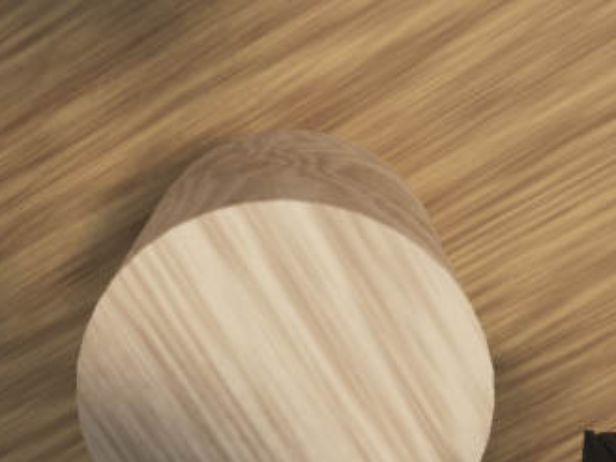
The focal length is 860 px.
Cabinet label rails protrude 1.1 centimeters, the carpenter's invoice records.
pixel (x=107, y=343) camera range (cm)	12
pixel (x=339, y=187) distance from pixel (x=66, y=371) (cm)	8
